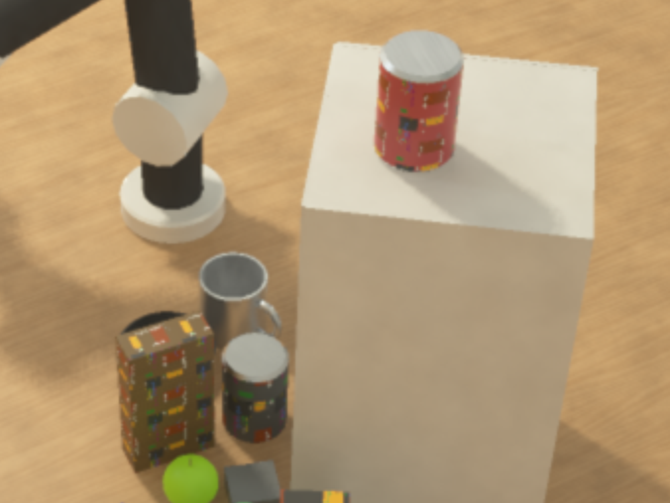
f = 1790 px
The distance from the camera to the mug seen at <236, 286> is 7.1 feet.
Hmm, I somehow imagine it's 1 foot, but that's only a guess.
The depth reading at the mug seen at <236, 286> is 7.1 feet.
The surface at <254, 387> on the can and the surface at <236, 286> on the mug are 0.8 feet apart.
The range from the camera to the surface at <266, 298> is 6.9 feet.
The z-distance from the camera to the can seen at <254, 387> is 6.4 feet.
